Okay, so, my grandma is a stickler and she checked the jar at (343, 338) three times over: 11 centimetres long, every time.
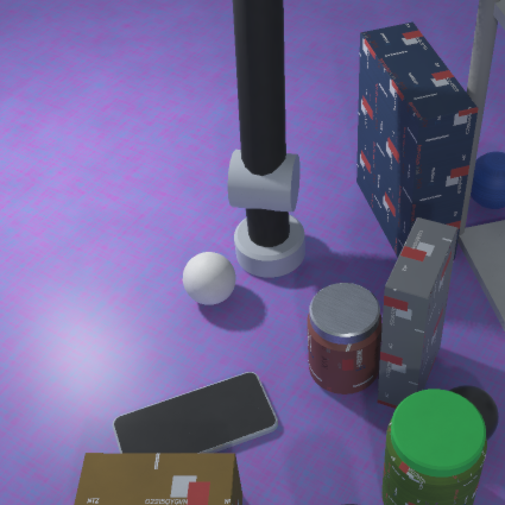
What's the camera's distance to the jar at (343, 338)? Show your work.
Physical size = 11.0 cm (your figure)
Edges: (344, 283), (344, 393)
Size in the image = 393 − 283 = 110 px
Focal length ≈ 840 px
Depth = focal length × physical size ÷ size in the image = 840 × 11.0 ÷ 110 = 84.0 cm
